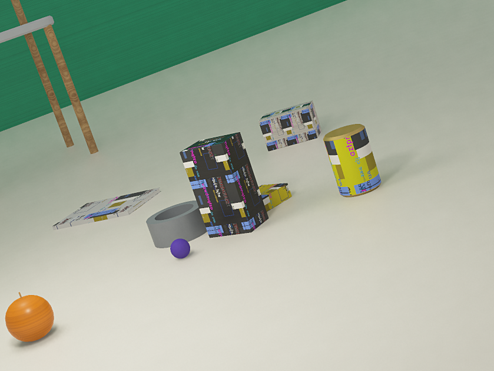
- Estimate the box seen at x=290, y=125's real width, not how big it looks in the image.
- 0.08 meters
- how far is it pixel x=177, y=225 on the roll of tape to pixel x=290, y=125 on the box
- 0.59 meters
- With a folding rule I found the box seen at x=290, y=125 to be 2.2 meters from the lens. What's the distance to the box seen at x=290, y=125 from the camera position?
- 2.2 meters
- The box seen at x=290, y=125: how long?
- 0.13 meters
